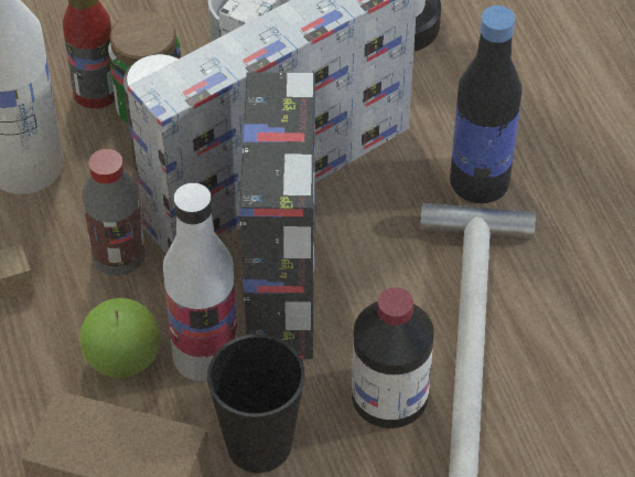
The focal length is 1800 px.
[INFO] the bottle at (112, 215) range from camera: 165 centimetres
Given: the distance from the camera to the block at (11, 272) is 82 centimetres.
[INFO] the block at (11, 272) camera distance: 82 centimetres
